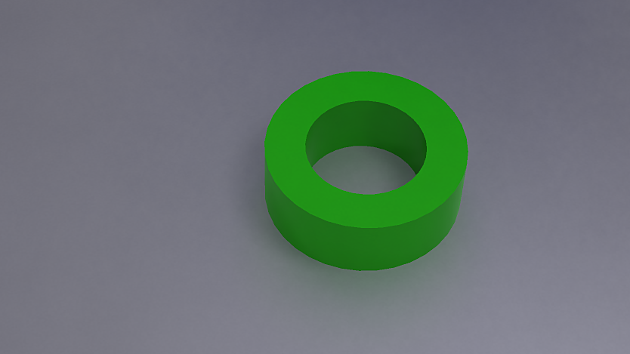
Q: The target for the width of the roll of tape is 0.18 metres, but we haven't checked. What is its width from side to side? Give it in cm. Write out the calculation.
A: Distance ≈ 37.5 cm
Opposite edges: (265, 170), (465, 170)
Span in pixels = 465 - 265 = 200 px
Focal length ≈ 1440 px
Real span = distance · span in pixels / focal length = 37.5 · 200 / 1440 = 5.2 cm
